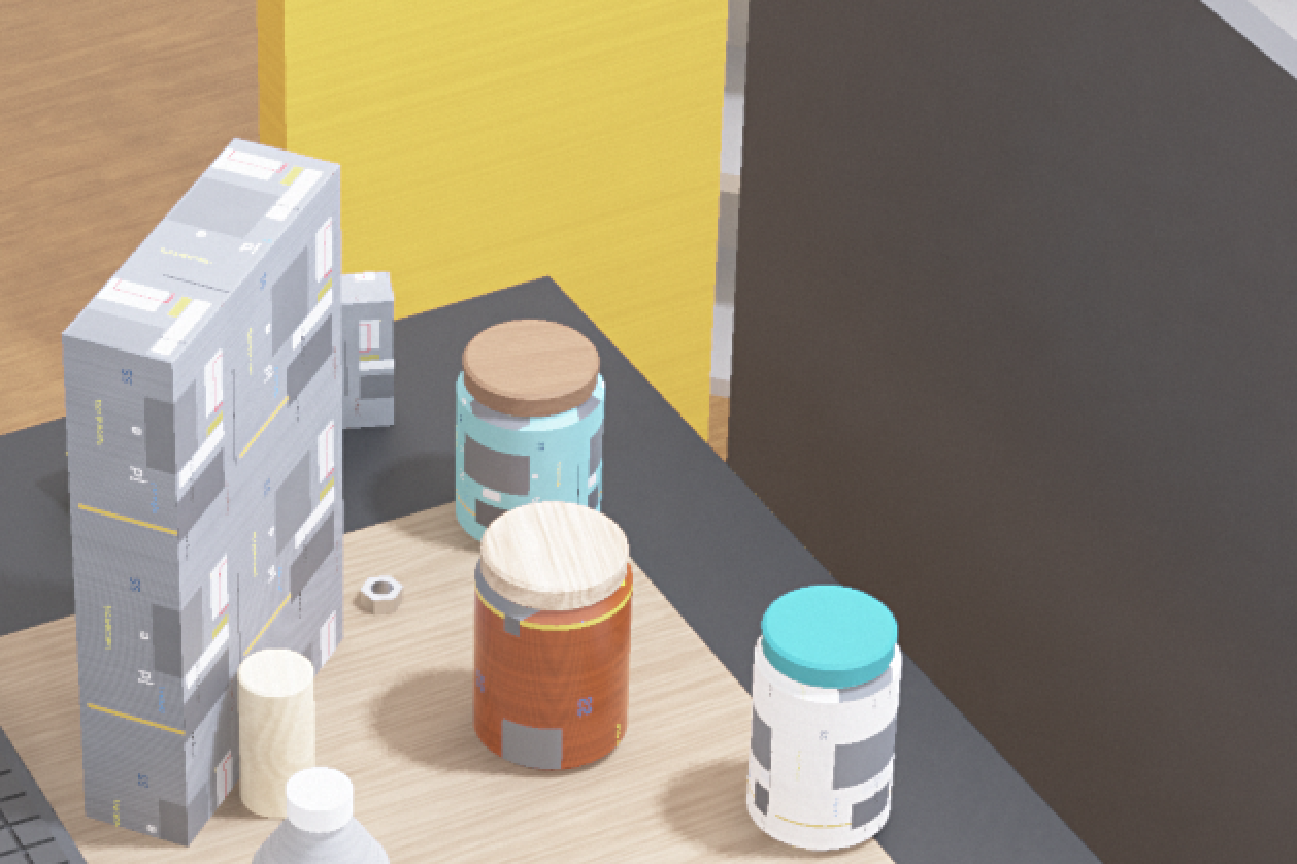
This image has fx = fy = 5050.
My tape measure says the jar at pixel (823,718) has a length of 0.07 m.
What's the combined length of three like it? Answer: That would be 0.21 m.
